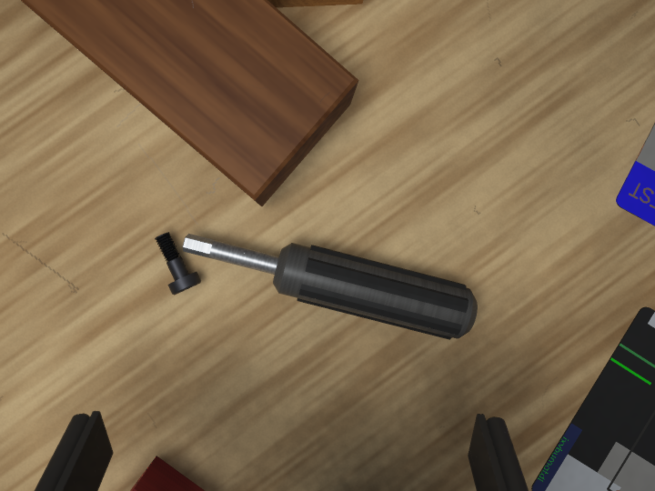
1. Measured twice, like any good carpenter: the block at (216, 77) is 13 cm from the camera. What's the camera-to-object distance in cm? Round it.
13
